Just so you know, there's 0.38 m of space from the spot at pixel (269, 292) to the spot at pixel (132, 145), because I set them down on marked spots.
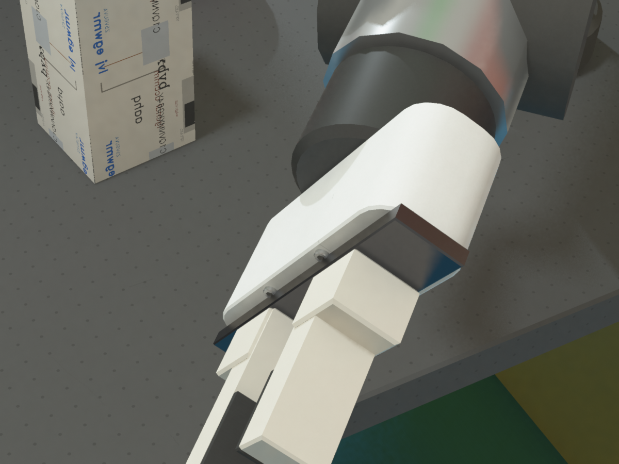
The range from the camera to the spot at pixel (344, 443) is 1.759 m.
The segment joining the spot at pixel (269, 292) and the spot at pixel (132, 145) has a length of 0.38 m.
